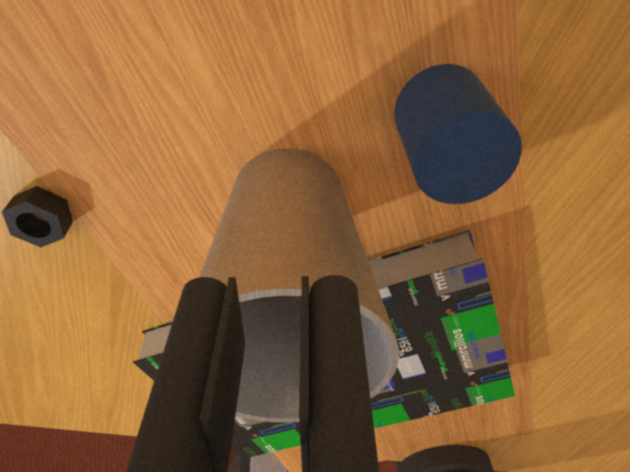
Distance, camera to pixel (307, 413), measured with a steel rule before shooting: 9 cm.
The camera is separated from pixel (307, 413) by 9 cm.
